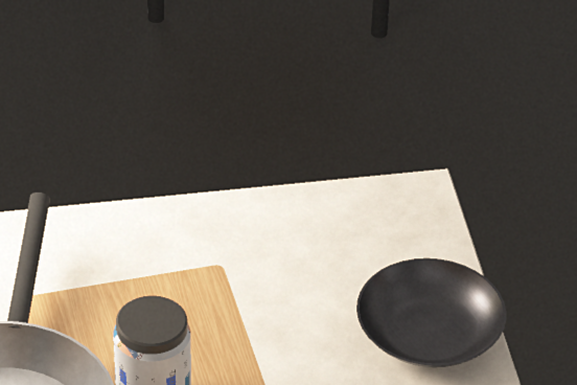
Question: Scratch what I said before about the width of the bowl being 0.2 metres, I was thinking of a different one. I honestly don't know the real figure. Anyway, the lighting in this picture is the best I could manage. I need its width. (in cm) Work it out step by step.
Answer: Depth ≈ 240.2 cm
Edge pixels: (356, 312), (505, 312)
Span in the image = 505 − 356 = 149 px
Focal length ≈ 2260 px
Actual span = depth × span in the image ÷ focal length = 240.2 × 149 ÷ 2260 = 15.8 cm
